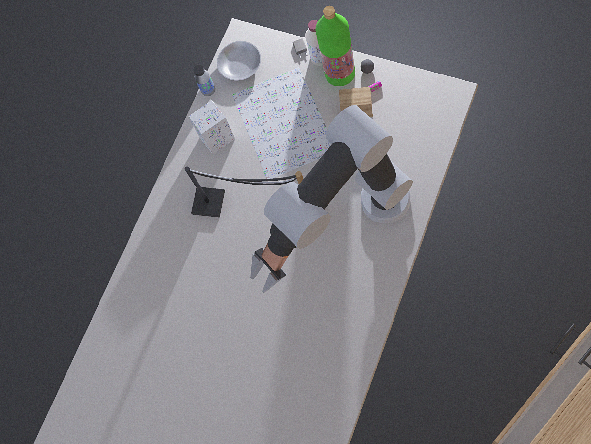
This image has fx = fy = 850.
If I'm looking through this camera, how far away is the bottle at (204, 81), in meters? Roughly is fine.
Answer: 2.4 meters
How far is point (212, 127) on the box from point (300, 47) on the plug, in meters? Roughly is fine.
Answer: 0.4 meters
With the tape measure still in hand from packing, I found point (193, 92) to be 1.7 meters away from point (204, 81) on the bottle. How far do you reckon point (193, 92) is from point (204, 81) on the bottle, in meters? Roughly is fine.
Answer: 1.7 meters
